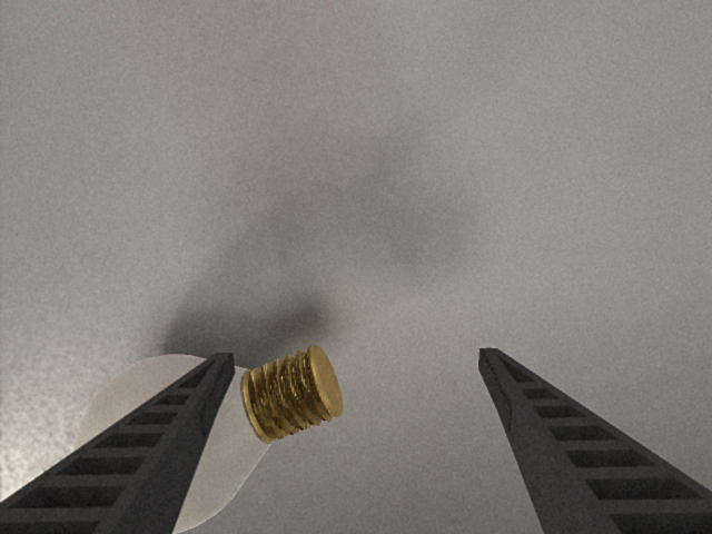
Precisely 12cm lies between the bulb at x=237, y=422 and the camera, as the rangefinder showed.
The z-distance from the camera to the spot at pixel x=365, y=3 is 12.1cm.
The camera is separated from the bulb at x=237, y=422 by 12cm.
